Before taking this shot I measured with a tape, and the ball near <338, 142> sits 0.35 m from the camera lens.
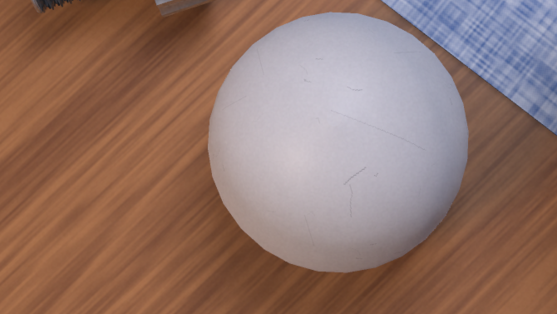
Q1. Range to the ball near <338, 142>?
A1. The distance between the lens and the ball near <338, 142> is 0.35 m.

